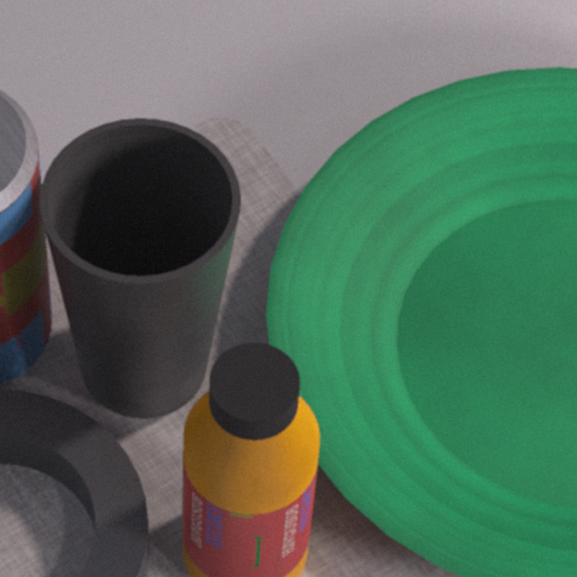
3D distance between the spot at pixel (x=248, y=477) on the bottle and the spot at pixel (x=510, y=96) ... 25.4 centimeters
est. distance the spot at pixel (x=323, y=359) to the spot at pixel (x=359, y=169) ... 8.8 centimeters
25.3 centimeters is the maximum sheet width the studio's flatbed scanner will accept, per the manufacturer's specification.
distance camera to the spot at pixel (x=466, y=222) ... 94.2 centimeters
